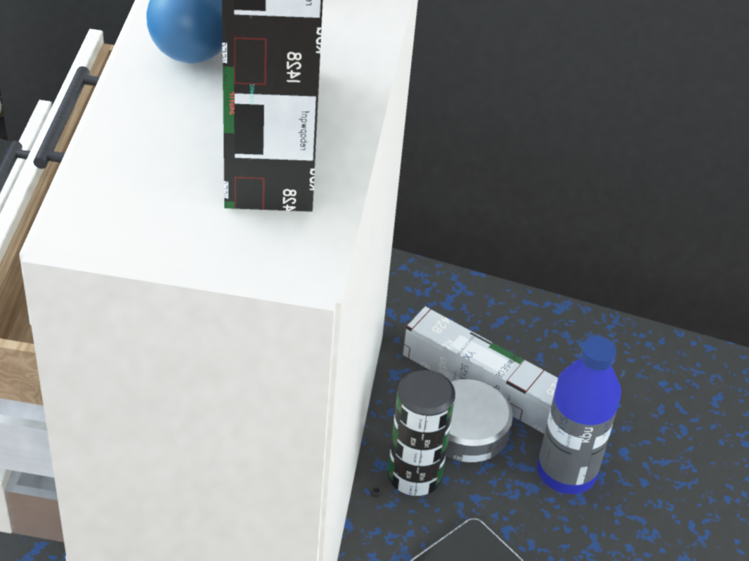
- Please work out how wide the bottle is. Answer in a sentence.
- Measured across, the bottle comes to 0.06 m.
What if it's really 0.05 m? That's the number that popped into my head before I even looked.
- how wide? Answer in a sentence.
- In reality, the bottle is 0.06 m wide.
